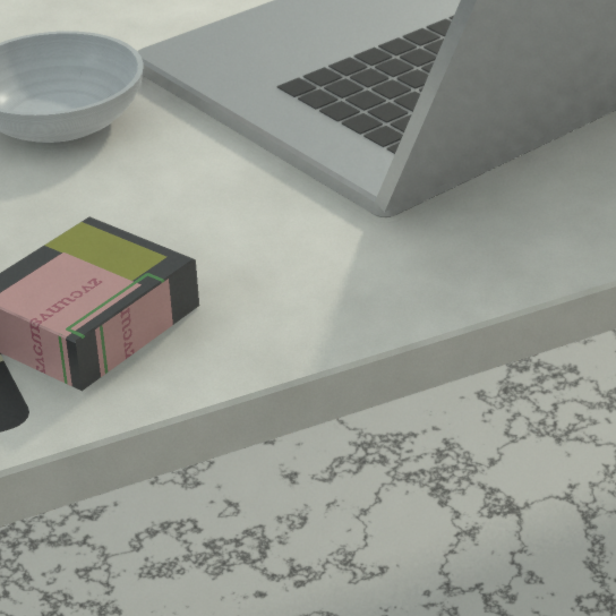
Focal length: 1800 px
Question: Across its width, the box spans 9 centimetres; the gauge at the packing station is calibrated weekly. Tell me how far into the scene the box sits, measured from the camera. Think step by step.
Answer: Actual size = 9.0 cm (your figure)
Edge pixels: (4, 354), (170, 250)
Apparent size = √((170 - 4)² + (354 - 250)²) = 196 px
Distance = focal length × actual size / apparent size = 1800 × 9.0 / 196 = 82.7 cm
